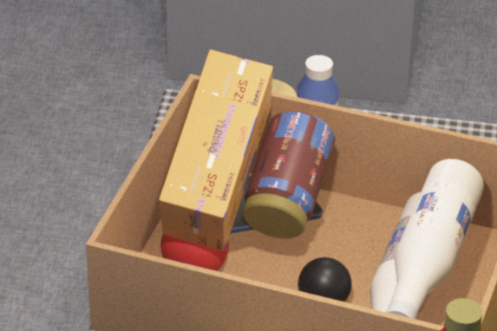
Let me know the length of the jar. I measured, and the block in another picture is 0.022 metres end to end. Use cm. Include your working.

Depth ≈ 204.9 cm
Edge pixels: (268, 234), (308, 114)
Apparent size = √((308 − 268)² + (234 − 114)²) = 126 px
Focal length ≈ 1950 px
Actual size = depth × apparent size ÷ focal length = 204.9 × 126 ÷ 1950 = 13.2 cm
